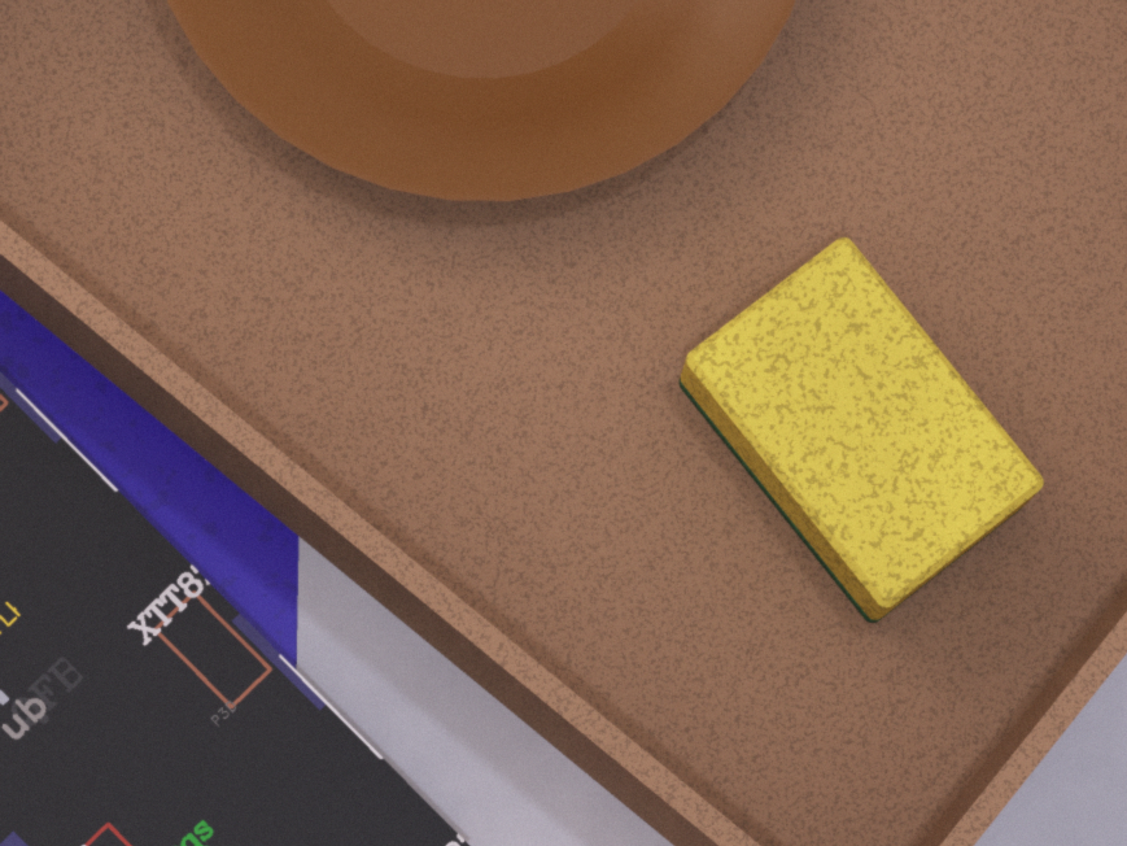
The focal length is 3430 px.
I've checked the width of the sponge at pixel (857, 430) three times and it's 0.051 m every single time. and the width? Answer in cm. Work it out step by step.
Real size = 5.1 cm, as given
Answer: 5.1 cm
